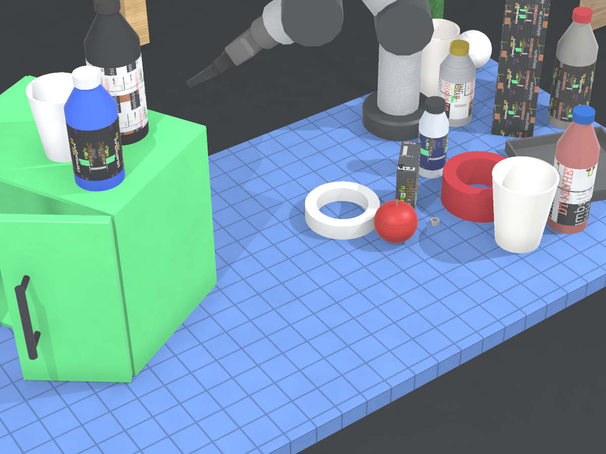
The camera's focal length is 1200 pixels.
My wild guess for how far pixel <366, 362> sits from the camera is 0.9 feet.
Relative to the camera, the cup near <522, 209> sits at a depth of 5.4 feet.
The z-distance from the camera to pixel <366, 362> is 5 feet.
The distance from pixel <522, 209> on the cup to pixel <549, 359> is 4.2 feet.
